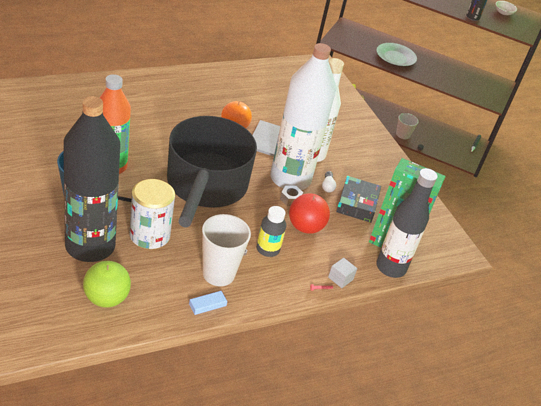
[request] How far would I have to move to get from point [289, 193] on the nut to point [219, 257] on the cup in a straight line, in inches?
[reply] roughly 12 inches
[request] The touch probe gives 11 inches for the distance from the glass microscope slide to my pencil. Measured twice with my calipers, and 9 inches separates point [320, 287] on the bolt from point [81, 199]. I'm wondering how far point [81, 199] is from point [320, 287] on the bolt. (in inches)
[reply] 9 inches
